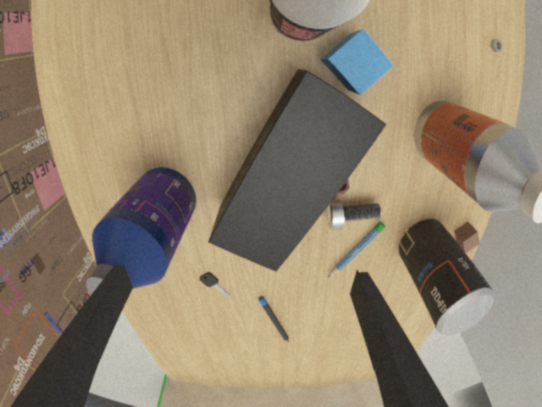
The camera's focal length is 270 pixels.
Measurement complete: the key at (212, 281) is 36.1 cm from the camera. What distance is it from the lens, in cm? 36.1 cm
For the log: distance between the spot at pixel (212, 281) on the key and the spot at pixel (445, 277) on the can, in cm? around 29.5 cm
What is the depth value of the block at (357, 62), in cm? around 19 cm
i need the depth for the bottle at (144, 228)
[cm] around 19.4 cm
